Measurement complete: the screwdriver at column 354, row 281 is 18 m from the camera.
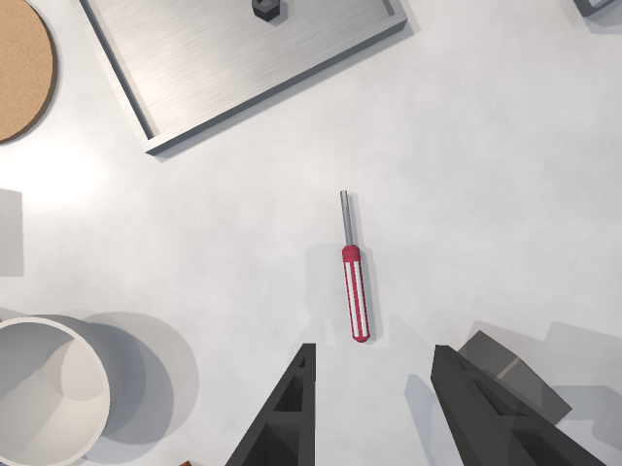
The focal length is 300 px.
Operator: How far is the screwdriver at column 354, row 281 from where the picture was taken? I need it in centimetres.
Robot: Roughly 18.4 cm. The 18 m figure must have the wrong number or unit.
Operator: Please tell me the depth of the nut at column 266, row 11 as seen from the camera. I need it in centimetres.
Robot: 17.9 cm
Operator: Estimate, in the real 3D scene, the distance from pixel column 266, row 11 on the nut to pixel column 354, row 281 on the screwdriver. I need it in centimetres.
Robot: 17.2 cm
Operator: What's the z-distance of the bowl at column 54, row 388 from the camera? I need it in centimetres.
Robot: 20.1 cm
